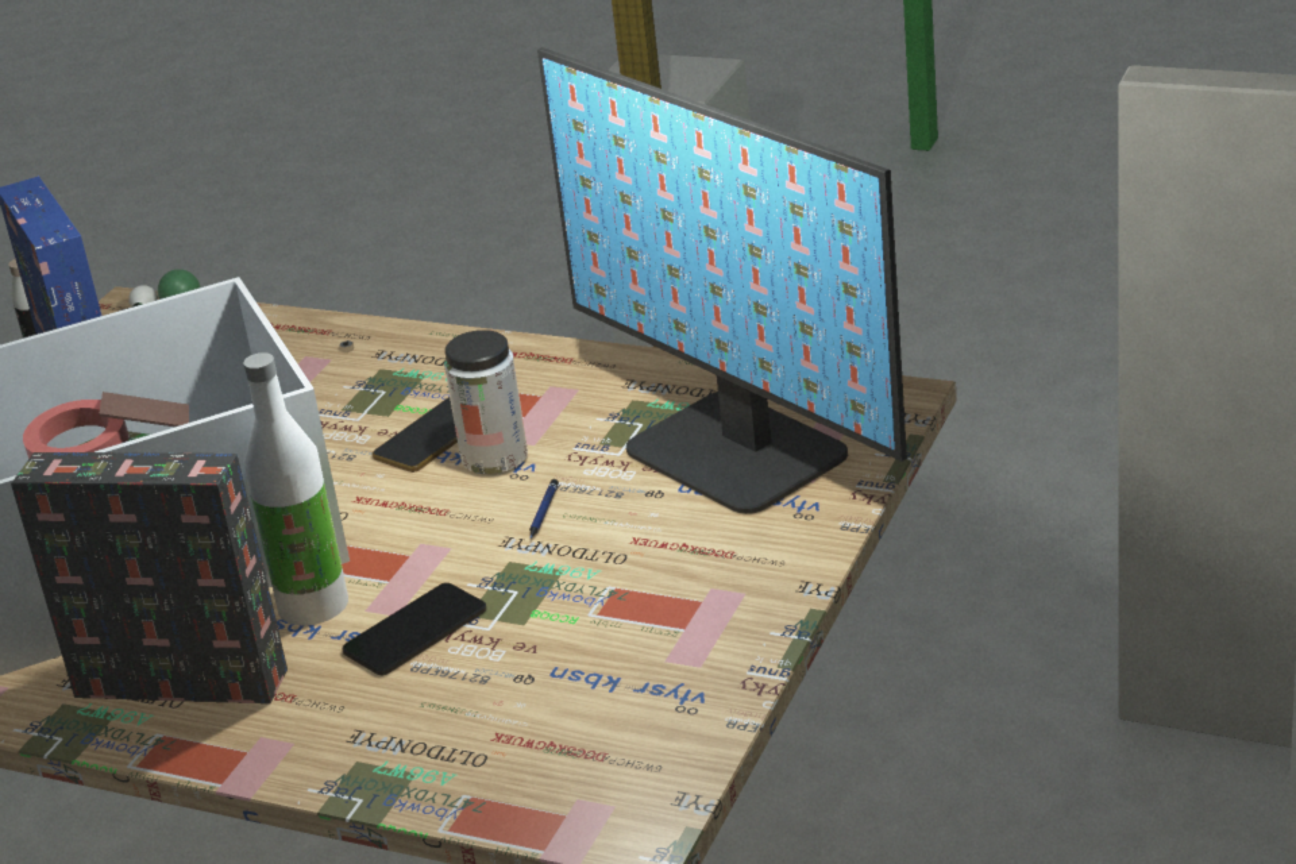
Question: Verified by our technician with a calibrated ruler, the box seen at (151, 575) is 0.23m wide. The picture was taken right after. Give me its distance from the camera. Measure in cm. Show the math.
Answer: Actual size ≈ 23.0 cm (as stated)
Opposite edges: (45, 602), (260, 552)
Apparent size = sqrt((260 - 45)^2 + (602 - 552)^2) = 221 px
Focal length ≈ 2320 px
Depth = focal length * actual size / apparent size = 2320 * 23.0 / 221 = 241.4 cm
